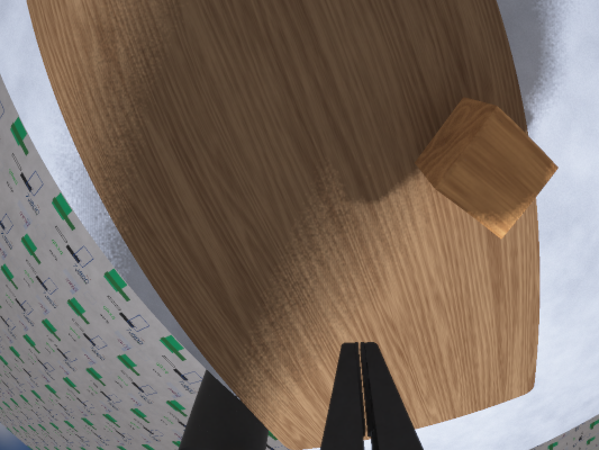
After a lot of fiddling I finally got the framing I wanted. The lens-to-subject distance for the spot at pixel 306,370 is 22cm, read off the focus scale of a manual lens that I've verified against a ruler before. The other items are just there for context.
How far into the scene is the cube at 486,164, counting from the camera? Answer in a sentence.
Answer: The range from the camera to the cube at 486,164 is 11.1cm.
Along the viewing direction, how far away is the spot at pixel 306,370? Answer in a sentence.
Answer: The distance between the lens and the spot at pixel 306,370 is 22cm.
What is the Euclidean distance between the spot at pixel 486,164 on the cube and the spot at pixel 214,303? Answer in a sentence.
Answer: In the real scene, the spot at pixel 486,164 on the cube and the spot at pixel 214,303 are separated by 16.6cm, point to point.
